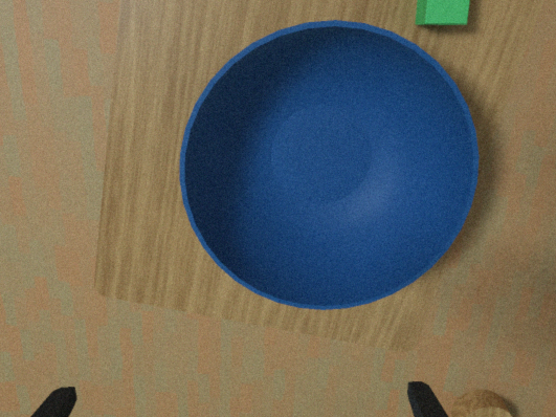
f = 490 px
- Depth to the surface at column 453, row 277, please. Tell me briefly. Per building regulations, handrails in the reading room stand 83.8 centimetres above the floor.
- Measured from the camera, the surface at column 453, row 277 is 37.3 centimetres away.
